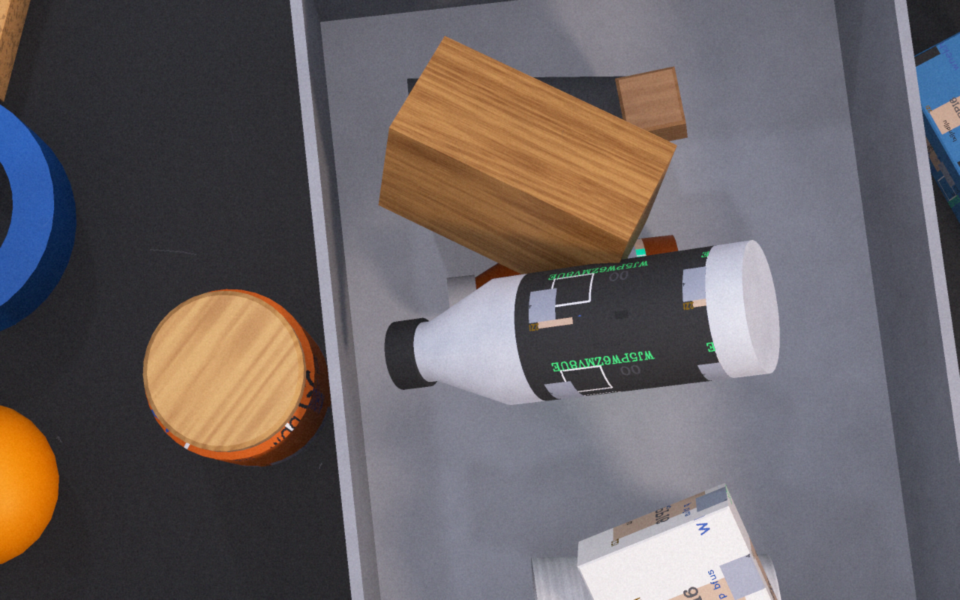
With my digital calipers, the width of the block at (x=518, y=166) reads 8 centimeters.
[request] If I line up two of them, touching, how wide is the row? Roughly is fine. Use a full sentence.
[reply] That would be 16 centimeters.
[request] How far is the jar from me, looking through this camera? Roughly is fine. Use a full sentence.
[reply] Relative to the camera, the jar sits at a depth of 57 centimeters.
